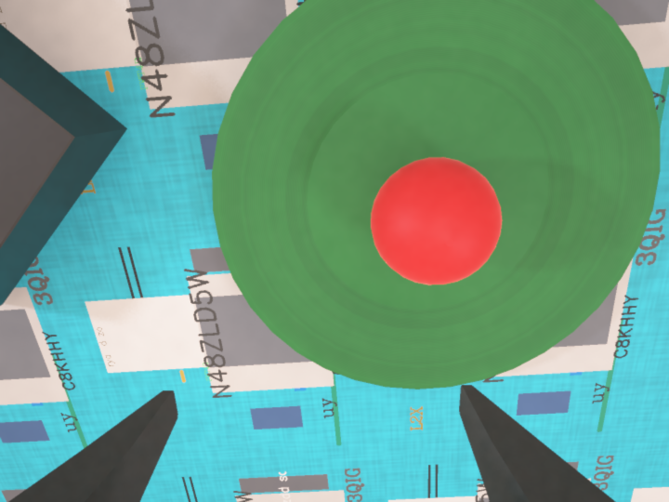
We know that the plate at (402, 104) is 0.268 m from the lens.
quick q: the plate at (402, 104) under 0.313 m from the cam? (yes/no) Yes
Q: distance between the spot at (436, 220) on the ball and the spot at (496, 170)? 0.095 m
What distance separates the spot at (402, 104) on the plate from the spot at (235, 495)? 0.381 m
